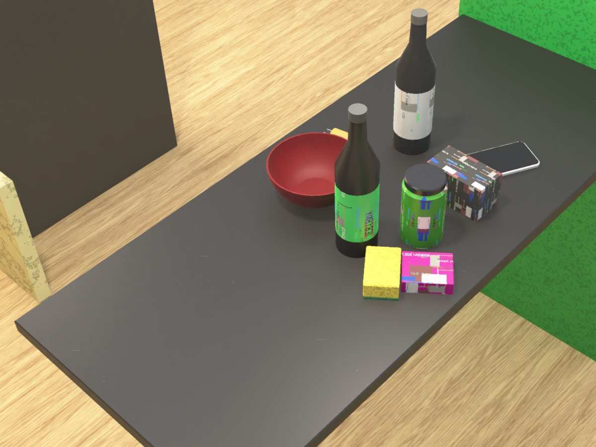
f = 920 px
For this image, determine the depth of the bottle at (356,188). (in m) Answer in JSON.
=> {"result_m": 1.51}
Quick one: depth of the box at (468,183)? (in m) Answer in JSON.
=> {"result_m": 1.64}
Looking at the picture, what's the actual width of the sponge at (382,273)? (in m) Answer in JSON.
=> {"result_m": 0.06}
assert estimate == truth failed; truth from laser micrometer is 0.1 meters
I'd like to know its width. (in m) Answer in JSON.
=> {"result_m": 0.1}
